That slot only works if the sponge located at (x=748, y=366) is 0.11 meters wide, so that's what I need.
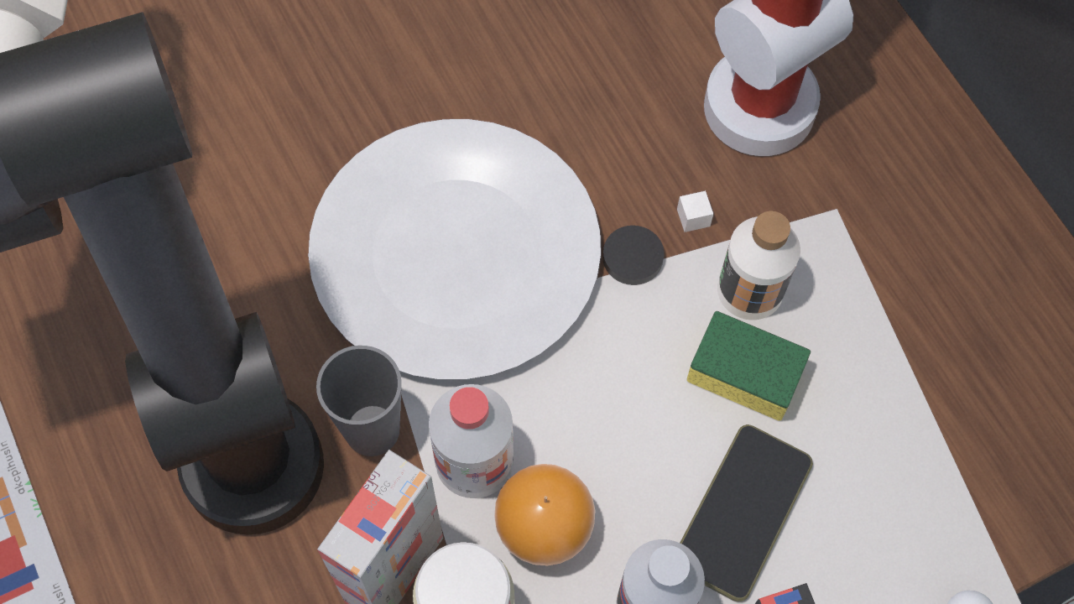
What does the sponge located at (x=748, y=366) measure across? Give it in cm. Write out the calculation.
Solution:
Depth ≈ 119.9 cm
Edge pixels: (700, 344), (796, 386)
Apparent span = sqrt((796 - 700)^2 + (386 - 344)^2) = 105 px
Focal length ≈ 1400 px
True span = depth * apparent span / focal length = 119.9 * 105 / 1400 = 9.0 cm
